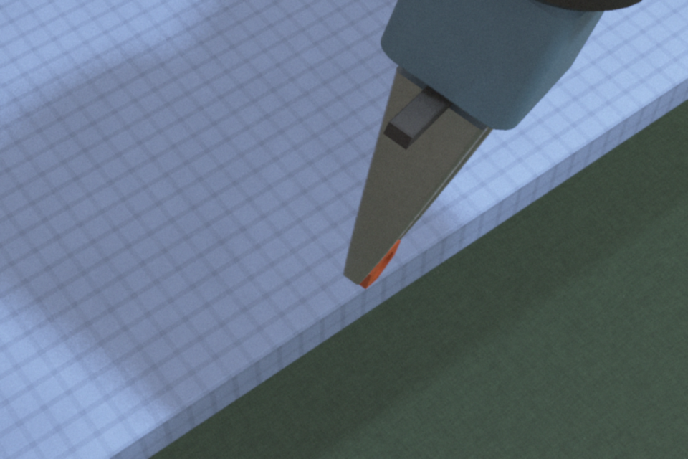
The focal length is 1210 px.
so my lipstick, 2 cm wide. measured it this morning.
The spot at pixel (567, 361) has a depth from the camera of 148 cm.
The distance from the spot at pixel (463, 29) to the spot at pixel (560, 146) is 34 cm.
